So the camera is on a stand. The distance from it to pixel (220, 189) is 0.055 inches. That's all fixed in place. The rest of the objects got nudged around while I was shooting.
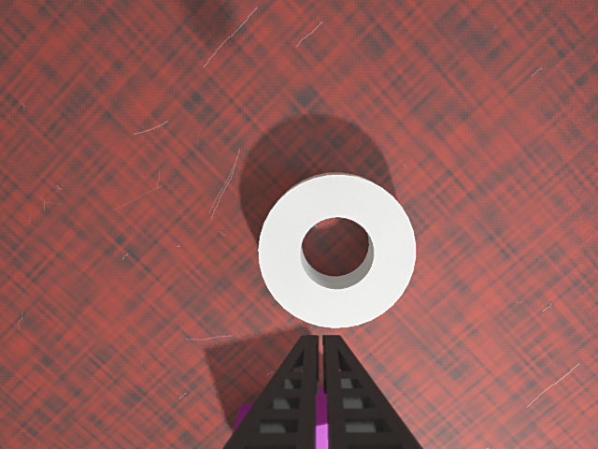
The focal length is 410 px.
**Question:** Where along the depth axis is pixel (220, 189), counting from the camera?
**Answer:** I think there's been a mix-up: it looks like 7.6 inches, not 0.055 inches.

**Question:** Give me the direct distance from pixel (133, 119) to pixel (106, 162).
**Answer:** about 0.9 inches

